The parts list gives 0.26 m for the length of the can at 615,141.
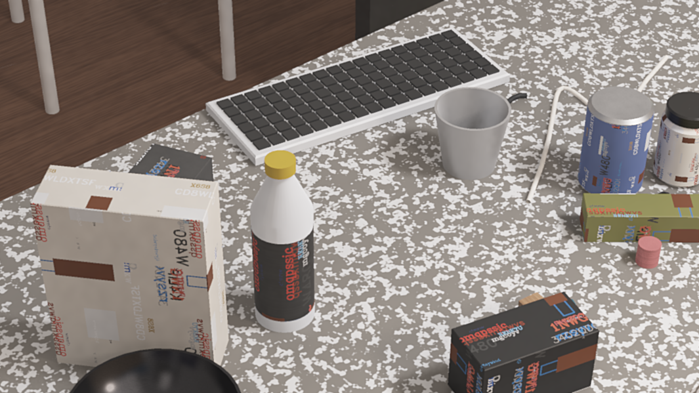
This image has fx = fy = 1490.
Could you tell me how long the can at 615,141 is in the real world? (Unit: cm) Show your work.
Actual size = 26.0 cm (as stated)
No estimate is needed, so the answer is 26.0 cm.
